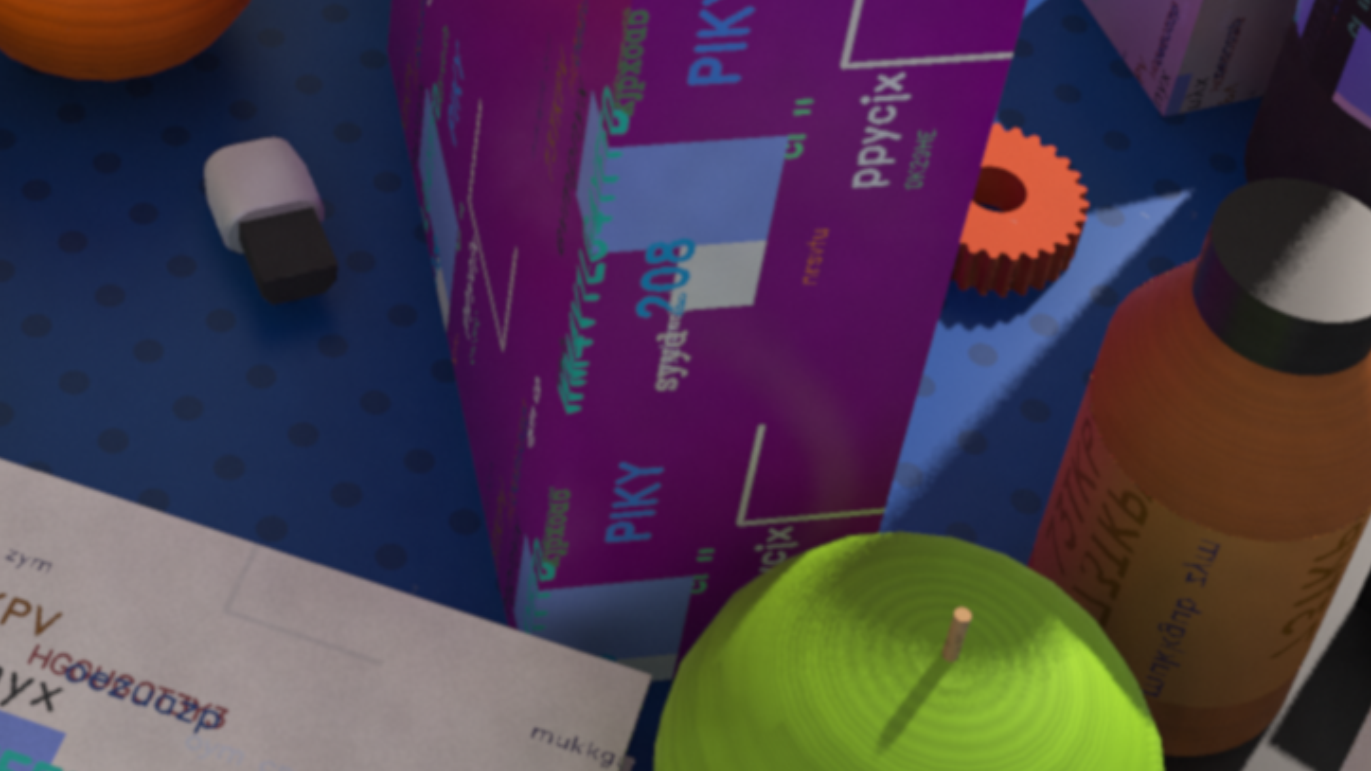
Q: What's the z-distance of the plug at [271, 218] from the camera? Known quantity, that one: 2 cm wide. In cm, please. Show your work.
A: Physical size ≈ 2.0 cm (from the question)
Endpoints: (223, 240), (320, 201)
Size in pixels = √((320 − 223)² + (240 − 201)²) = 105 px
Focal length ≈ 3020 px
Distance = focal length × physical size ÷ size in pixels = 3020 × 2.0 ÷ 105 = 57.5 cm
